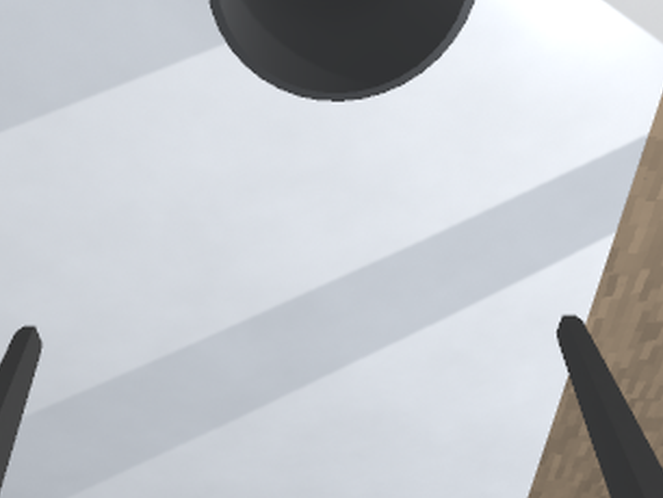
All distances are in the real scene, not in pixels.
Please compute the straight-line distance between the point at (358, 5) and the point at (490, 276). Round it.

approx. 19 centimeters

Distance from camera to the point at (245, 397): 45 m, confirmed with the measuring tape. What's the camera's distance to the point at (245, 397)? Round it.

45 m can't be right. It looks like about 45 centimeters.

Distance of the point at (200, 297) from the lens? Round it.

approx. 39 centimeters

